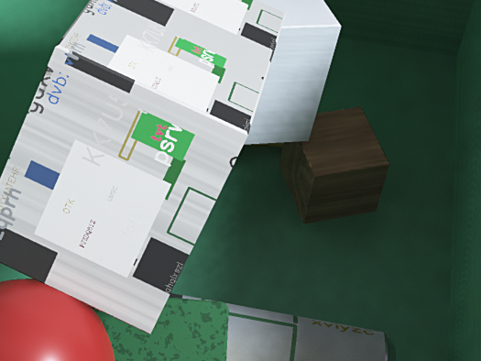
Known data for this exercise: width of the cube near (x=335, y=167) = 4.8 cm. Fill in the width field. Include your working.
Physical size = 4.8 cm (your figure)
There's nothing to calculate: the width is 4.8 cm.
